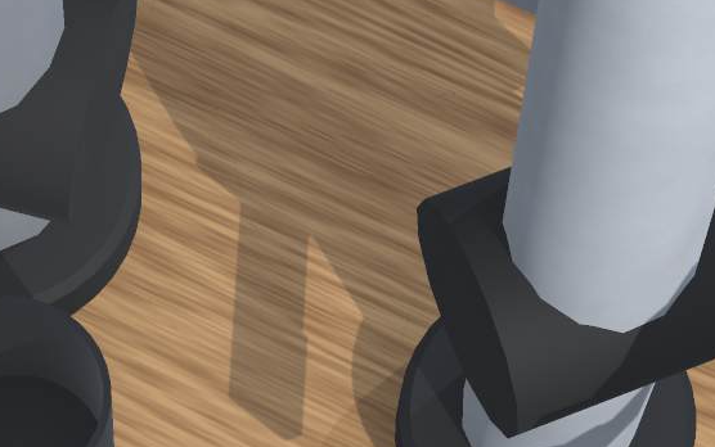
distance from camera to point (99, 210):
1.45 meters
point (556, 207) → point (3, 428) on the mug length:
0.36 meters
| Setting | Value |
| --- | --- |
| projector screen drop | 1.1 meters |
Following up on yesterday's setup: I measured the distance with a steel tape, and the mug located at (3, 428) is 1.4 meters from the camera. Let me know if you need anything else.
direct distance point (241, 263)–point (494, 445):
0.14 meters
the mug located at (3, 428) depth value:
1.4 meters
